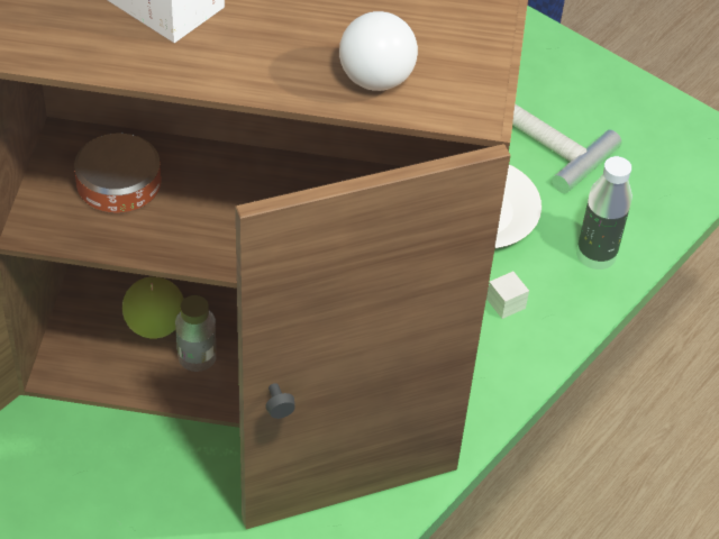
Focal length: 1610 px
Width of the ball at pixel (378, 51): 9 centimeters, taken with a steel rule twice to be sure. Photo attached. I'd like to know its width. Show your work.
Real span = 9.0 cm (as stated)
There's nothing to calculate: the width is 9.0 cm.
